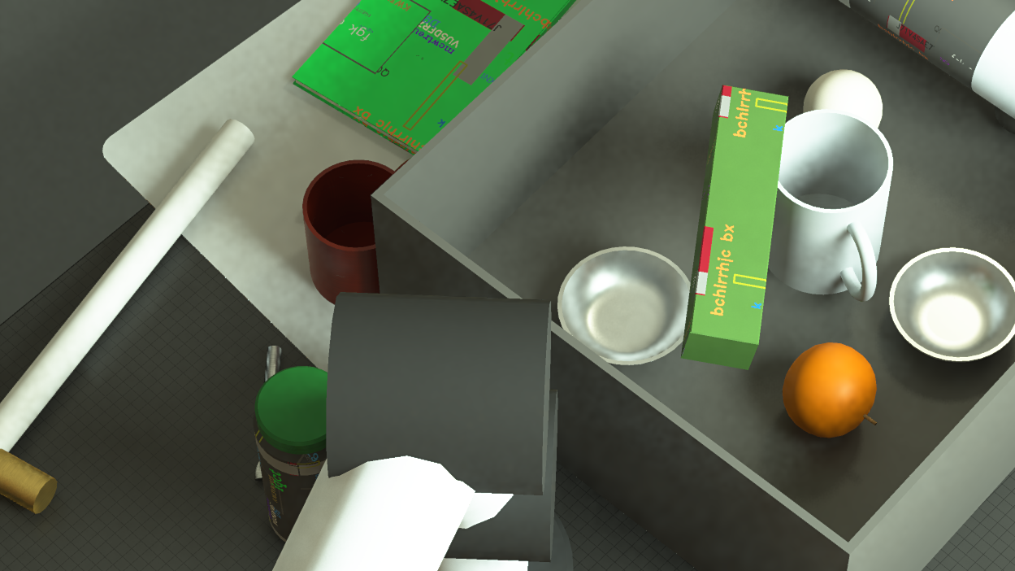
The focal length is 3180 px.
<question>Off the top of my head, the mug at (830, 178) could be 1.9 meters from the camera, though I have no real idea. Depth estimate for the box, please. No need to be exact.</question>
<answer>Roughly 2.1 meters.</answer>
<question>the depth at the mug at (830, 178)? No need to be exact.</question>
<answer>Roughly 2.3 meters.</answer>
